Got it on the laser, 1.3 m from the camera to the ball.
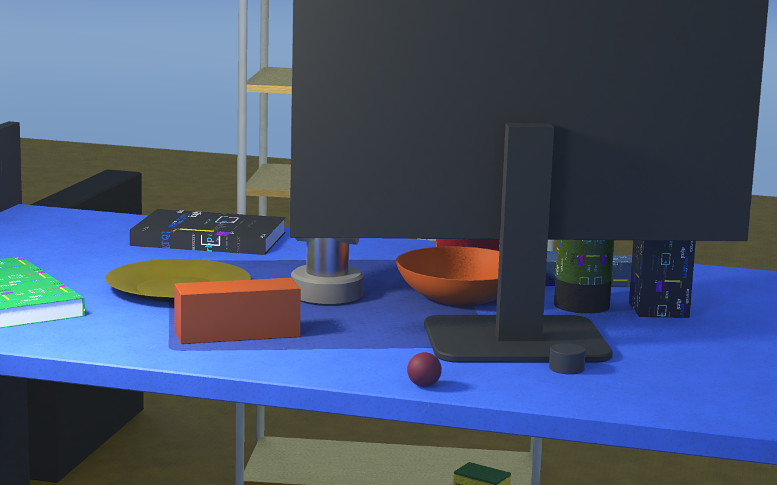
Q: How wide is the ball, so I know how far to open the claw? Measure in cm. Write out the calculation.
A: Depth = 130.0 cm, as given
Opposite edges: (407, 369), (441, 369)
Apparent size = 441 − 407 = 34 px
Focal length ≈ 1570 px
True size = depth × apparent size ÷ focal length = 130.0 × 34 ÷ 1570 = 2.8 cm
